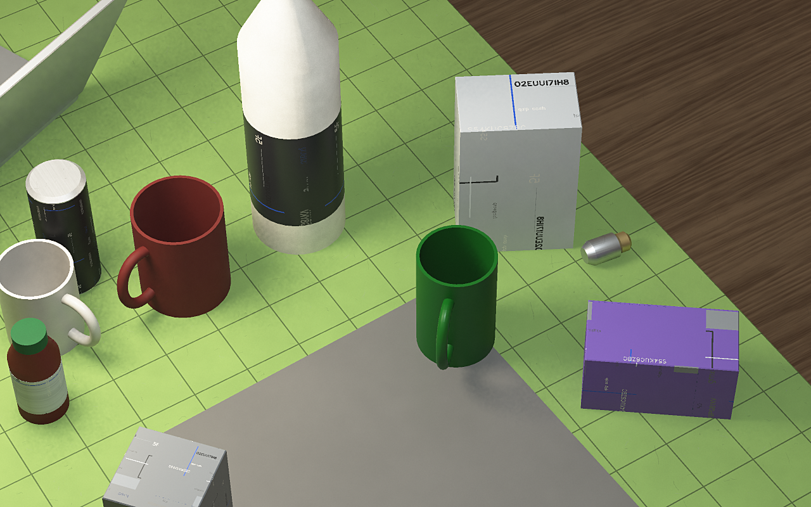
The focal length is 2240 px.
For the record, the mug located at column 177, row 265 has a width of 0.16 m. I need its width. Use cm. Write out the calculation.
Real size = 16.0 cm (given)
There's nothing to calculate: the width is 16.0 cm.
